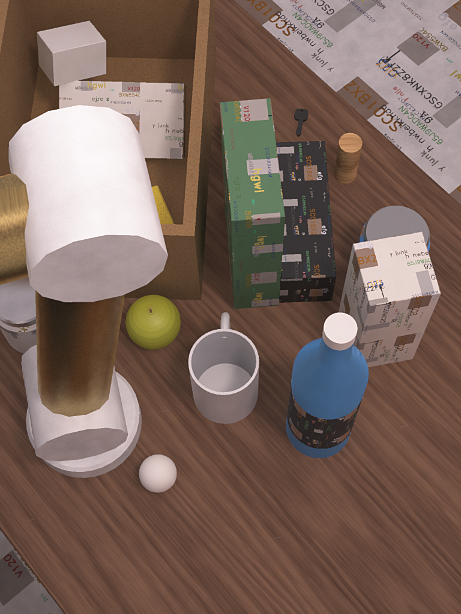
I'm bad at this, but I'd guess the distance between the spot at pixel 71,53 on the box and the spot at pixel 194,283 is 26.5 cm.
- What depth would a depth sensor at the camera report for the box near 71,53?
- 122.7 cm or so.
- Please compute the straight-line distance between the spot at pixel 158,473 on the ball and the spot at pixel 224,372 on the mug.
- Straight line: 15.6 cm.
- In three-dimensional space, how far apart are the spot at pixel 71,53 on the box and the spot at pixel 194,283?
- About 33.2 cm, straight-line.
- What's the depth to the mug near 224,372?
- I'd say 118 cm.
